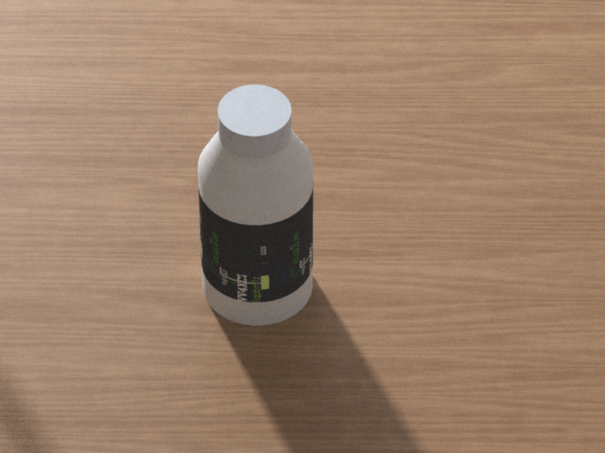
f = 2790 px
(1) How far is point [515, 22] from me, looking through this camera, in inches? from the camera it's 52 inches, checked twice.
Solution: 52 inches.
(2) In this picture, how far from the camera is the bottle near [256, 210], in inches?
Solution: Around 44.8 inches.
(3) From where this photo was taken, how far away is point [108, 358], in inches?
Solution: Around 46.4 inches.
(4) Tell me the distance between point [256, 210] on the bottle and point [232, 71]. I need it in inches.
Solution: Around 6.8 inches.
